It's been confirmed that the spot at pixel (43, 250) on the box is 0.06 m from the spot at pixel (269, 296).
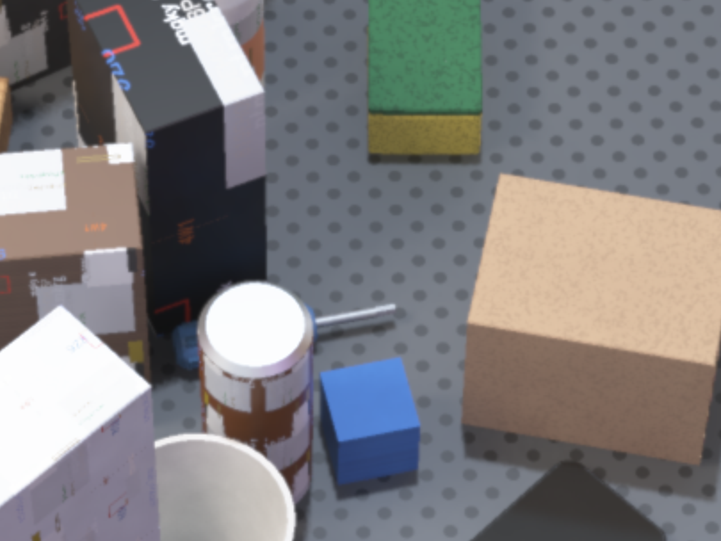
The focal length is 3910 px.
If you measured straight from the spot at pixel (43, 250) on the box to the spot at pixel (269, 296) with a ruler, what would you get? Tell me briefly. From what you told me, 0.06 m.
